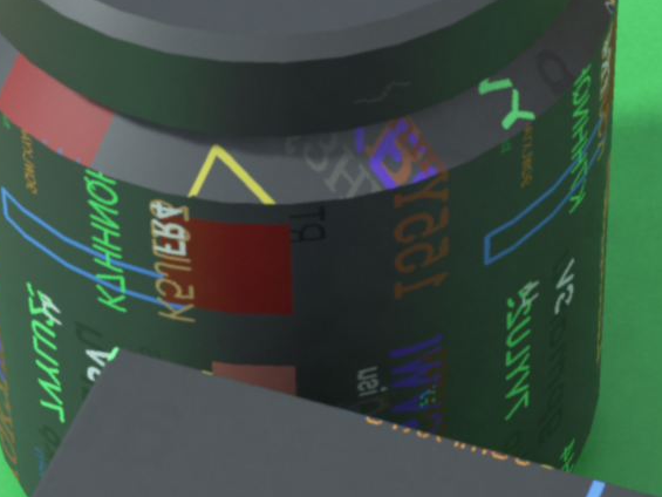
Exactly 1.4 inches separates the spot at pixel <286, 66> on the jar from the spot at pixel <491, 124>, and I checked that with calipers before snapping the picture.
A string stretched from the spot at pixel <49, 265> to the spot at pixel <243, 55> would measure 2.3 inches.
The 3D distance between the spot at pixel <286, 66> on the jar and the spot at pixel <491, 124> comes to 1.4 inches.
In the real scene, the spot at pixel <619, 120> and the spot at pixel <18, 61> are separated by 6.5 inches, point to point.
